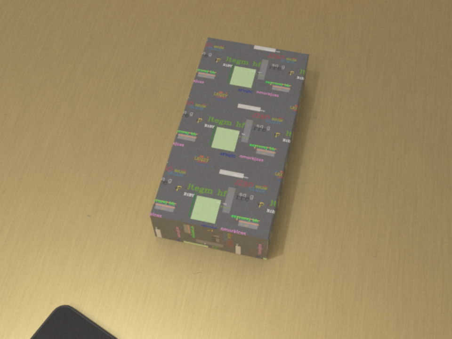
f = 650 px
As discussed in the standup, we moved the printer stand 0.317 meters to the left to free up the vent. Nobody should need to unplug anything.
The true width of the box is 0.089 meters.
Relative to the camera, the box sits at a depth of 0.498 meters.
